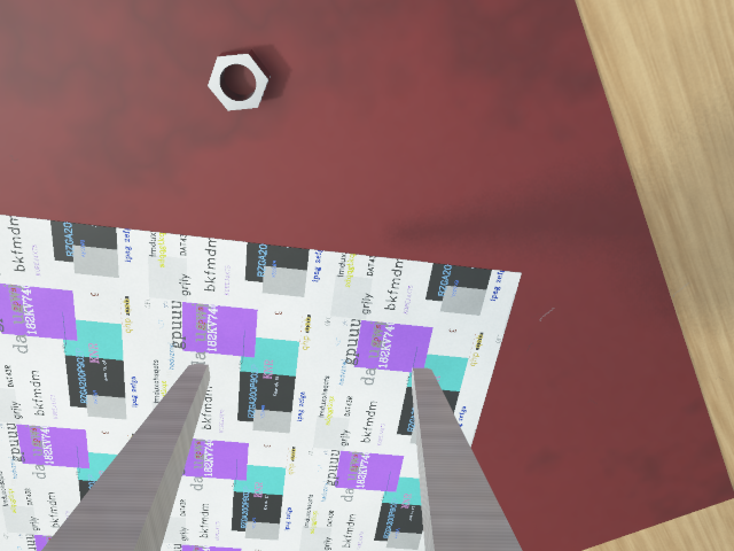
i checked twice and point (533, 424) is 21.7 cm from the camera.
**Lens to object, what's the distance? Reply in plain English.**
It's 21.7 cm away.

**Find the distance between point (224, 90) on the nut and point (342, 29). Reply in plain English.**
It comes to 3.3 cm.

